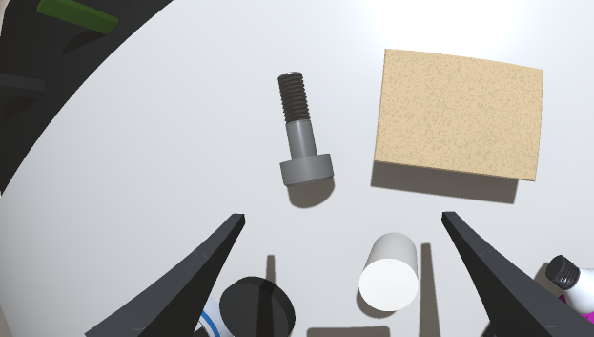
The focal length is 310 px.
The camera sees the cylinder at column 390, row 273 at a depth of 13 centimeters.
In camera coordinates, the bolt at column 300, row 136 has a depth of 17 centimeters.
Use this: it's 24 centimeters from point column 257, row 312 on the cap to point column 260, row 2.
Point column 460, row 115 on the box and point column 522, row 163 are 5 centimeters apart.
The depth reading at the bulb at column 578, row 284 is 12 centimeters.
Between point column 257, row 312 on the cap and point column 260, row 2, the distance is 24 centimeters.
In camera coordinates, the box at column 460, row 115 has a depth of 15 centimeters.
